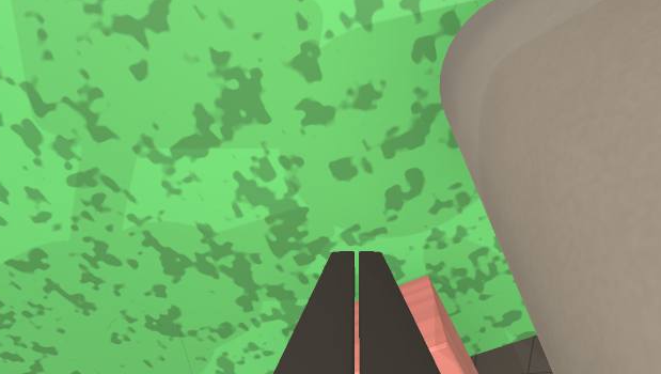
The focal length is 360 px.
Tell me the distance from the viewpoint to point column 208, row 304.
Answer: 146 mm
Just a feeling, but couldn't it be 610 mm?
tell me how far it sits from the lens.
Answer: 146 mm
